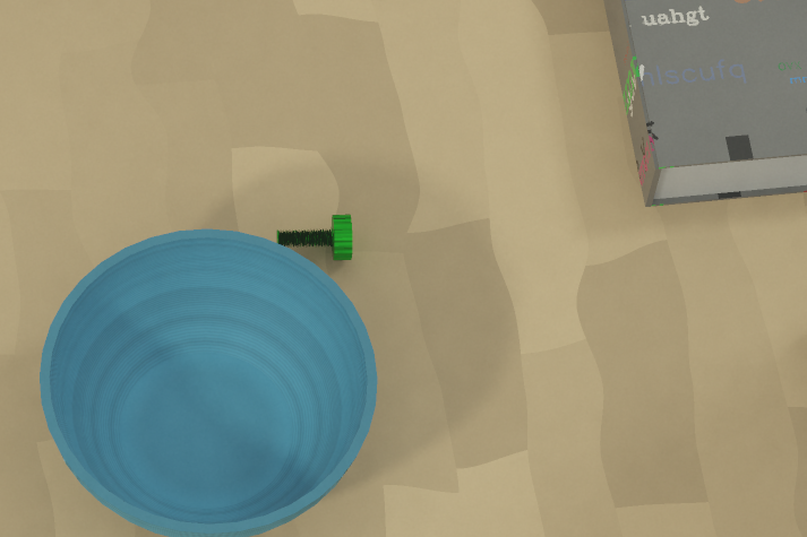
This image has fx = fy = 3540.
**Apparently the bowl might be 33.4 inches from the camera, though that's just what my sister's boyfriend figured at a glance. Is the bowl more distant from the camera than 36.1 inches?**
Yes.

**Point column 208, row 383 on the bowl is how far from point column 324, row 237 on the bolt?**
2.4 inches.

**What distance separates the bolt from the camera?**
43.7 inches.

